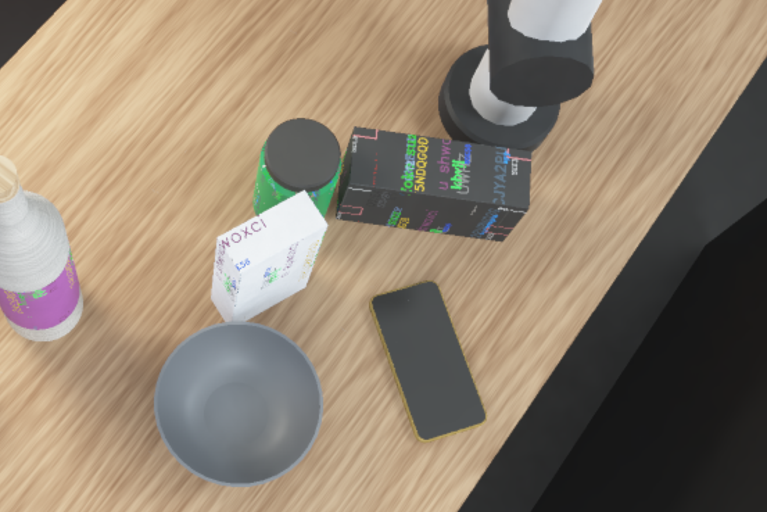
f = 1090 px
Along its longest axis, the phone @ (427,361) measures 6 inches.
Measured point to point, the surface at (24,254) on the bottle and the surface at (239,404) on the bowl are 11.1 inches apart.
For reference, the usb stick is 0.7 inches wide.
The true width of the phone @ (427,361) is 2.9 inches.
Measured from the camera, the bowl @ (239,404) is 41.1 inches away.
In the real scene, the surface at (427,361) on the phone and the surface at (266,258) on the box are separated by 9.3 inches, point to point.
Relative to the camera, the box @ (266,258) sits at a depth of 36 inches.
